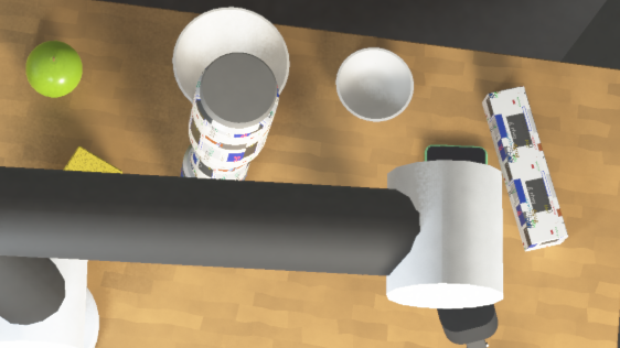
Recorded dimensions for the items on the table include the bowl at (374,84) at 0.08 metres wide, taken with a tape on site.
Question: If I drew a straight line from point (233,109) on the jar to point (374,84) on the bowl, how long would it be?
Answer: 0.4 metres.

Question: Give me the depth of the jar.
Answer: 1.71 metres.

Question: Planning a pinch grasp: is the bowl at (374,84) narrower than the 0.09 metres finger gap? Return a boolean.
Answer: True

